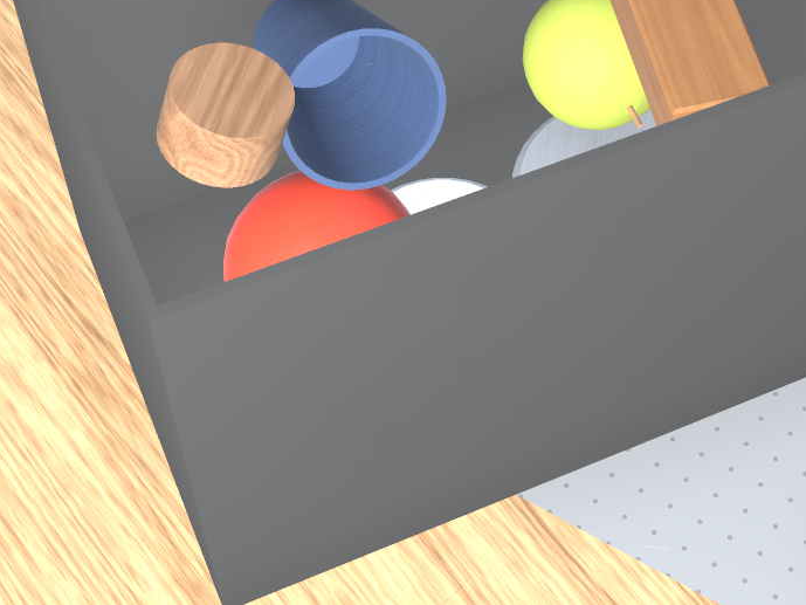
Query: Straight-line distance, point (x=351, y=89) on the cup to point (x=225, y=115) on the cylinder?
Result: Approx. 12 centimetres.
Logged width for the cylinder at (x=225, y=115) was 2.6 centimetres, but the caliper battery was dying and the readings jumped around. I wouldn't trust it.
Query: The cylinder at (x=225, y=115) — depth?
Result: Approx. 77.9 centimetres.
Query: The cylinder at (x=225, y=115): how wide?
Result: Approx. 4.6 centimetres.
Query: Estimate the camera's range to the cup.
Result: Approx. 89.4 centimetres.
